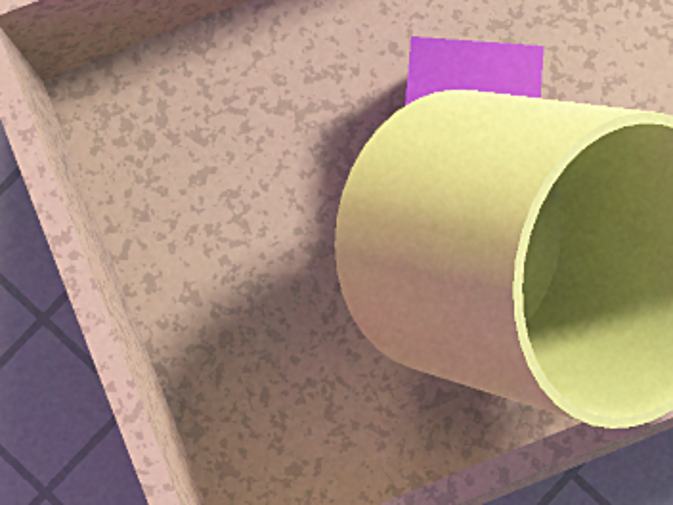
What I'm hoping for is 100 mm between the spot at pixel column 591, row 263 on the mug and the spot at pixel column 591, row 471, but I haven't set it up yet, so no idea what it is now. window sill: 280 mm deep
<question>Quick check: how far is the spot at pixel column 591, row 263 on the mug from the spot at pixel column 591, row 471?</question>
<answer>I get 80 mm.</answer>
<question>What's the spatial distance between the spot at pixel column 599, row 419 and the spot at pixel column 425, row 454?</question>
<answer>About 125 mm, straight-line.</answer>
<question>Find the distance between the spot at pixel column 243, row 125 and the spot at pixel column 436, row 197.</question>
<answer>The distance is about 146 mm.</answer>
